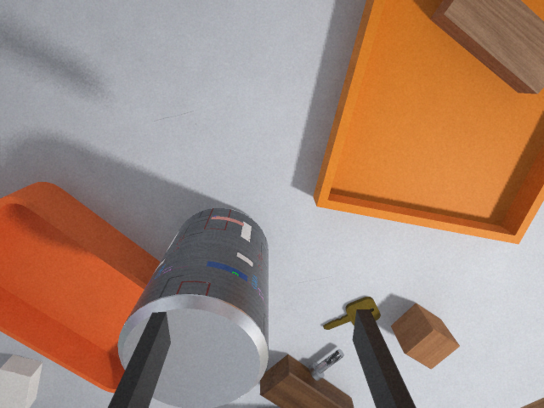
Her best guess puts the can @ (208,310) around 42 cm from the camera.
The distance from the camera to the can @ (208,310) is 14 cm.
